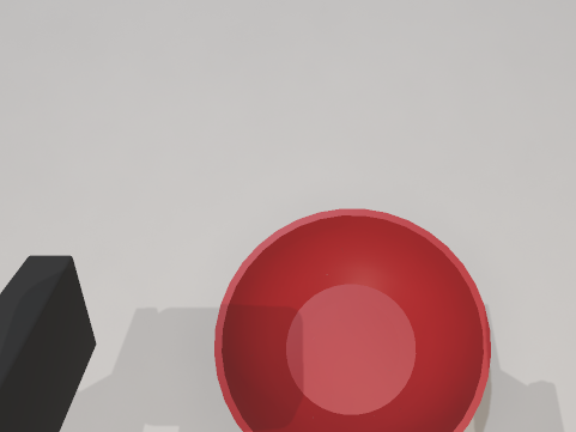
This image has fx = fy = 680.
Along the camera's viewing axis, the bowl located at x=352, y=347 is 29.8 cm out.
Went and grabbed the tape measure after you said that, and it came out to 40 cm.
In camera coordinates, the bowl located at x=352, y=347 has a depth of 40 cm.
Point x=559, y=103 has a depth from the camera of 43.9 cm.
